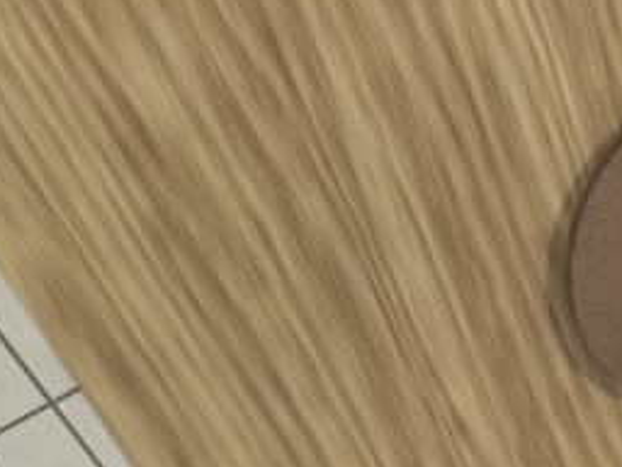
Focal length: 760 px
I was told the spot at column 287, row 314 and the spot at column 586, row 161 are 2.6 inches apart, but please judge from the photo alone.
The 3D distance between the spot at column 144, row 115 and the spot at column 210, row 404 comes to 2.6 inches.
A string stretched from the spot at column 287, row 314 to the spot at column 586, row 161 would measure 3.1 inches.
